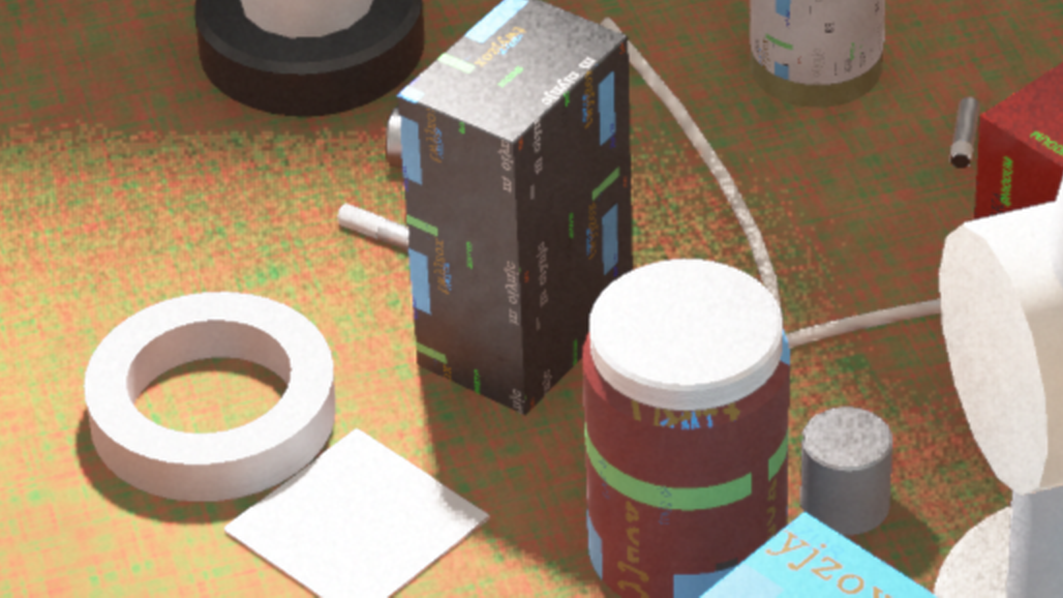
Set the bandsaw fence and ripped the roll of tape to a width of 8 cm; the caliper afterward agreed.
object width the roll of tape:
8 cm.
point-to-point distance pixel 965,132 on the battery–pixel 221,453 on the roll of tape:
30 cm.
